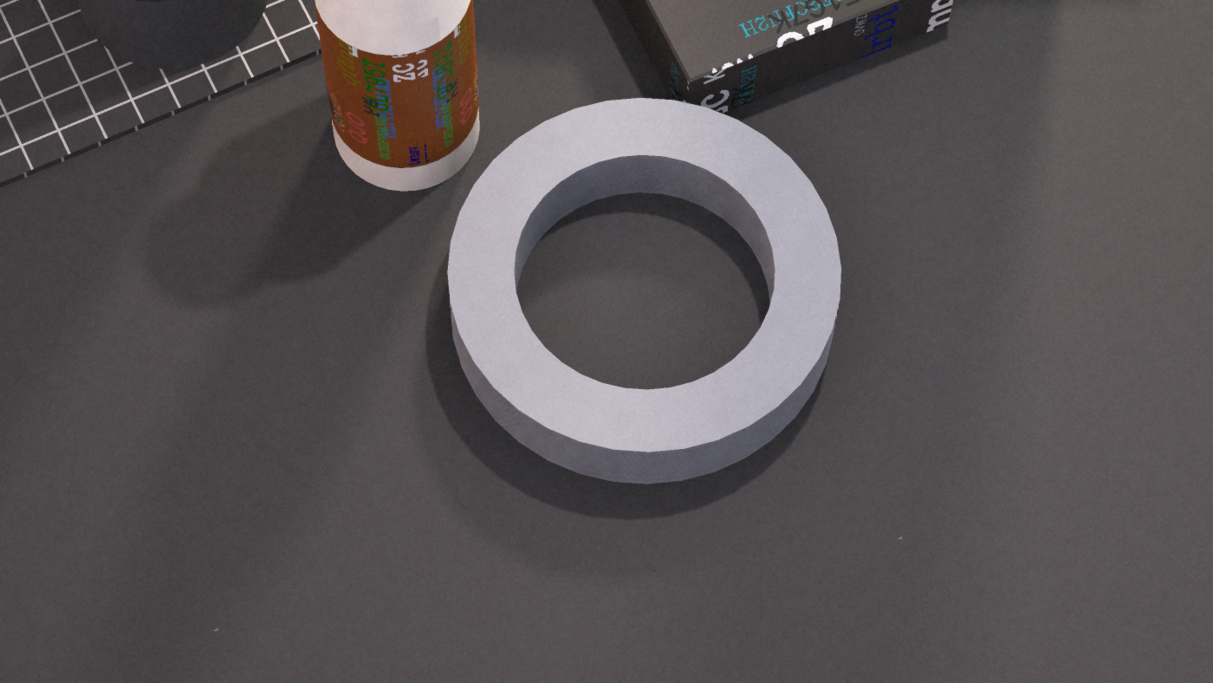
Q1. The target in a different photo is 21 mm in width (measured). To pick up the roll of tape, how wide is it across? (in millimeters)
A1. 114

